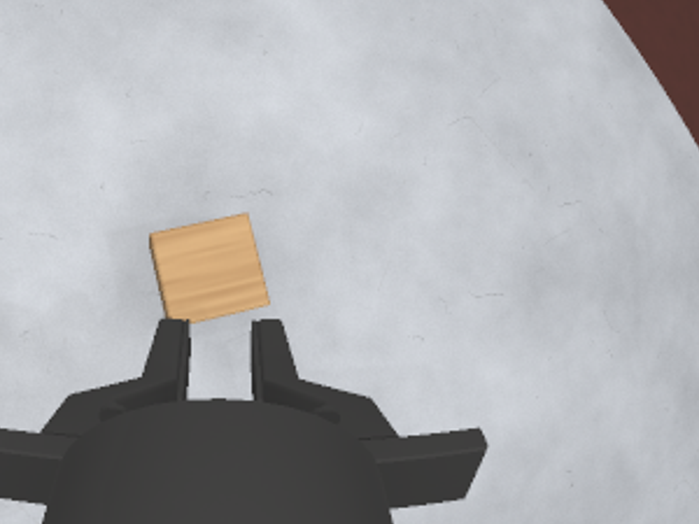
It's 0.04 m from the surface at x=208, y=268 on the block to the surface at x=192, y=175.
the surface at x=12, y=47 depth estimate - 0.15 m
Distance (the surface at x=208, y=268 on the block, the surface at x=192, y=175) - 0.04 m
